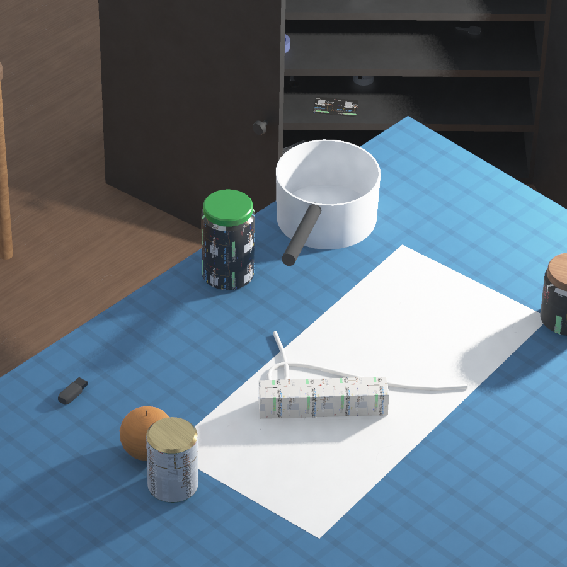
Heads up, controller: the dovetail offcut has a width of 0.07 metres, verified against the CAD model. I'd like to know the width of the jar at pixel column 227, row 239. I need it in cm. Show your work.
Depth ≈ 404.3 cm
Opposite edges: (201, 240), (254, 240)
Size in the image = 254 - 201 = 53 px
Focal length ≈ 2570 px
Real size = depth · size in the image / focal length = 404.3 · 53 / 2570 = 8.3 cm
